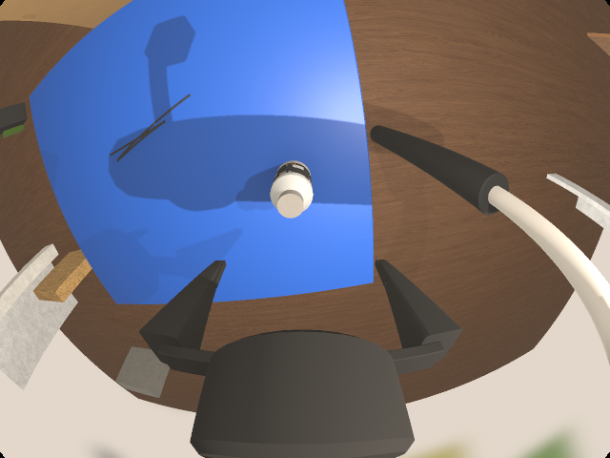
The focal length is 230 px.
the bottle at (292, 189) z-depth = 26.7 centimetres
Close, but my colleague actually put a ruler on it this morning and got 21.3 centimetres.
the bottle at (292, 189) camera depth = 21.3 centimetres
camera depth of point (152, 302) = 40.4 centimetres
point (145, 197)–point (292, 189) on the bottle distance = 23.8 centimetres
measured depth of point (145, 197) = 29 centimetres
